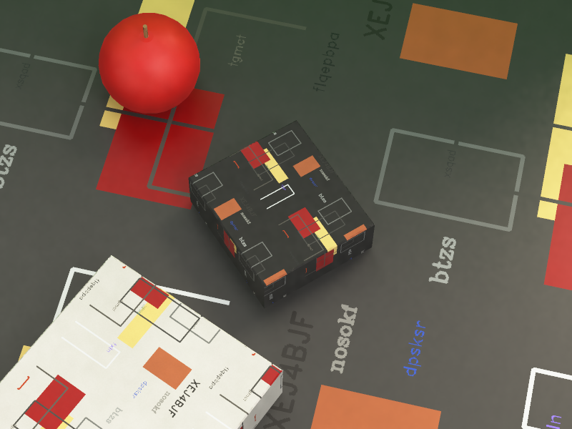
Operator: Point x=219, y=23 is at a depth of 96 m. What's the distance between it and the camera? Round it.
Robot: Roughly 96 centimeters. The 96 m figure must have the wrong number or unit.
